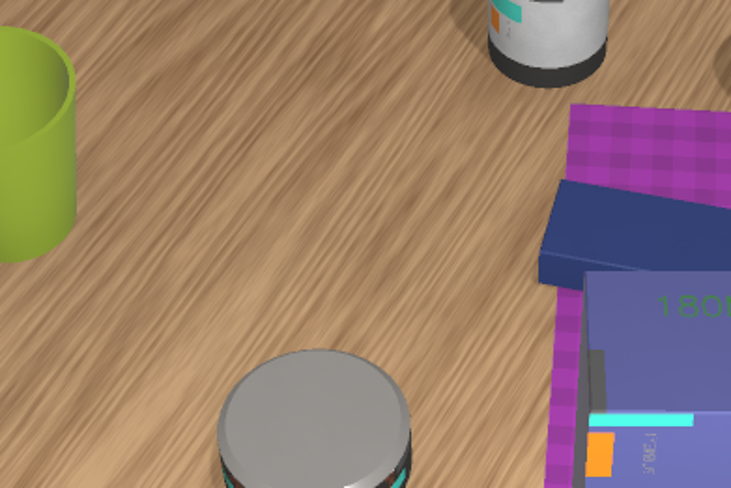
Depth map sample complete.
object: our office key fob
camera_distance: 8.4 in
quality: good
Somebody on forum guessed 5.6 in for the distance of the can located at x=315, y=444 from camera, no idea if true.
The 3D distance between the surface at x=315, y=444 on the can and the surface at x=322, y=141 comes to 8.6 in.
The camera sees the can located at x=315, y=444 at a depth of 34.9 in.
